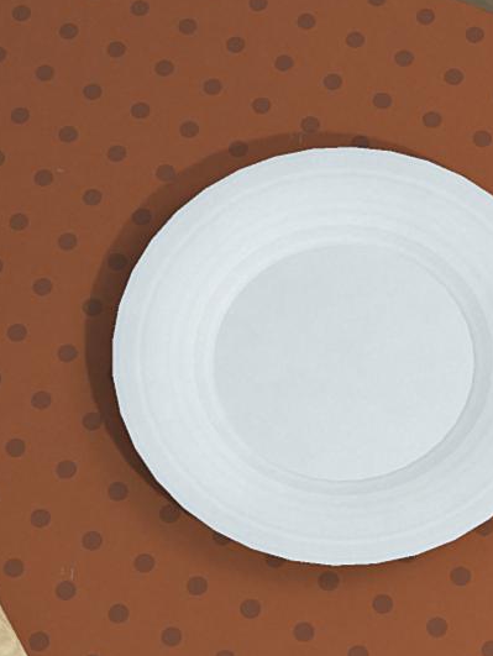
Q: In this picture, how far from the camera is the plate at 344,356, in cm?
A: Approximately 112 centimetres.
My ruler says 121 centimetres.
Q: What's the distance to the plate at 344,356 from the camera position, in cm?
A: Depth: 121 centimetres.
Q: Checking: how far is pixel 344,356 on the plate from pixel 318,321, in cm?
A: Straight line: 2 centimetres.
